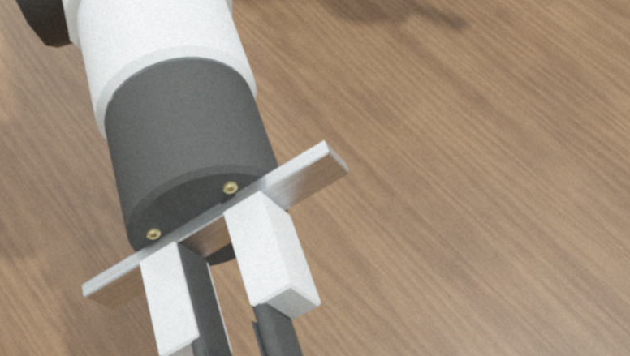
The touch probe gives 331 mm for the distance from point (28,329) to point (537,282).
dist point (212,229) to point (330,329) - 241 mm
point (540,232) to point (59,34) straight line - 318 mm
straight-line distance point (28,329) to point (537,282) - 331 mm
